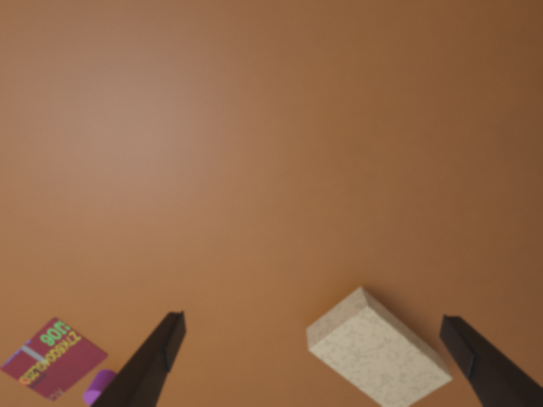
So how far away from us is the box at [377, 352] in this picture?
About 21.9 cm.
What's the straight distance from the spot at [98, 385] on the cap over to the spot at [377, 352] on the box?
About 22 cm.
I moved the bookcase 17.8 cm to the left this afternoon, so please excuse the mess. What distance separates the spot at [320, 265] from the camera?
About 22 cm.
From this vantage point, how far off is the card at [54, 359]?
About 26 cm.
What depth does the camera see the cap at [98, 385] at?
About 25 cm.
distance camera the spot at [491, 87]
About 17.4 cm.
